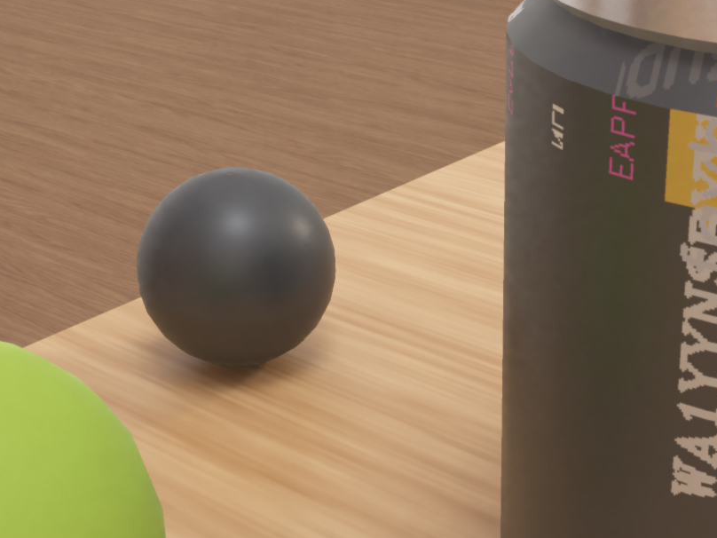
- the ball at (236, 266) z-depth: 27.1 cm
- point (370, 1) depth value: 421.6 cm
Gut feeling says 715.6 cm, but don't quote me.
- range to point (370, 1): 421.6 cm
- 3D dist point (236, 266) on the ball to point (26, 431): 10.6 cm
